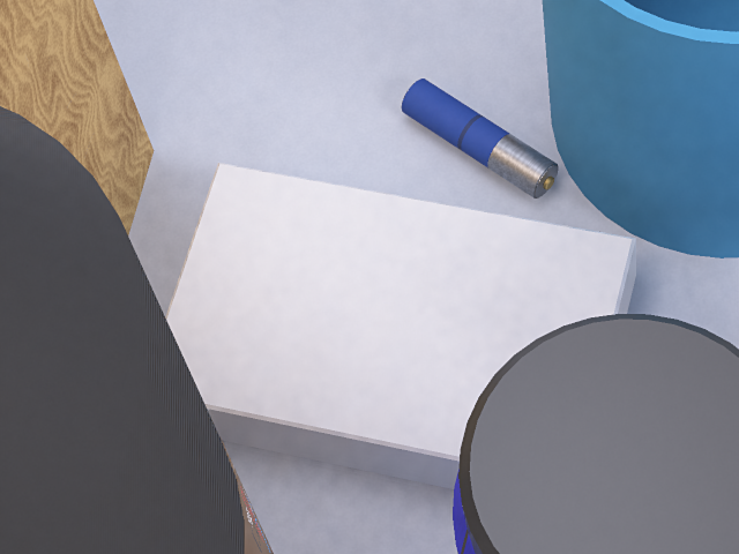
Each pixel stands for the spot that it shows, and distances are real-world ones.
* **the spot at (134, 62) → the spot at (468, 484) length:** 25.8 cm
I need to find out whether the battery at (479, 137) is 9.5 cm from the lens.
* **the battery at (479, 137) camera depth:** 54.4 cm
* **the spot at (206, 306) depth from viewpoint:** 51.9 cm
